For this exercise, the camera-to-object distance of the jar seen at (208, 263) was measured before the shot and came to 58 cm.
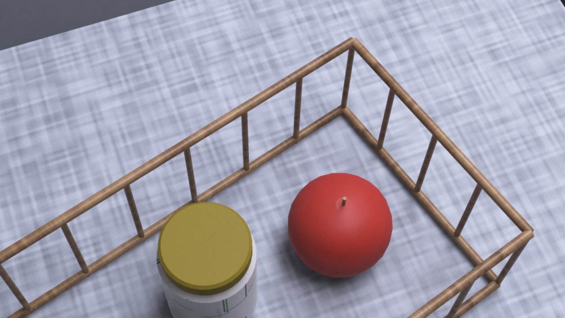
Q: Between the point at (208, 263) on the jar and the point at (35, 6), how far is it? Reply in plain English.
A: 79 cm
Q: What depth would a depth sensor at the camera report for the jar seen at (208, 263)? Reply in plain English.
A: I'll go with the given 58 cm.
